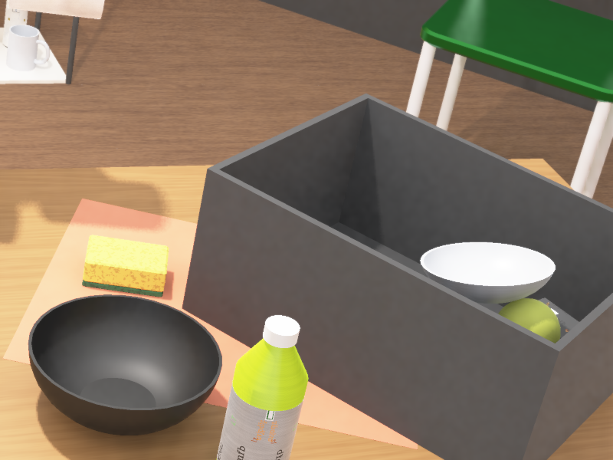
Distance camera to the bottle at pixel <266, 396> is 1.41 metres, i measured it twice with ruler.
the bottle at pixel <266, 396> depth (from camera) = 1.41 metres
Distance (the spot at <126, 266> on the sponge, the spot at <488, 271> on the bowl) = 0.42 metres
